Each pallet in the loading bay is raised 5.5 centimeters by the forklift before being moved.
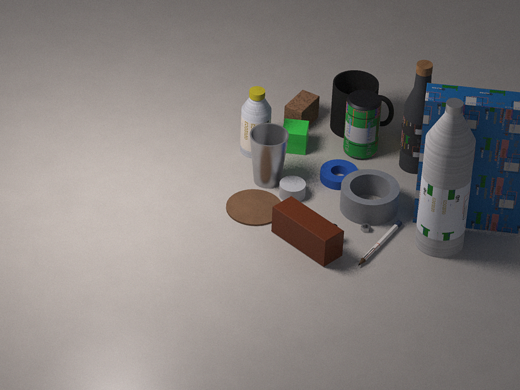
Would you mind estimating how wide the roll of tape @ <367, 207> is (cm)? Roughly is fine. I'd say 11 centimeters.
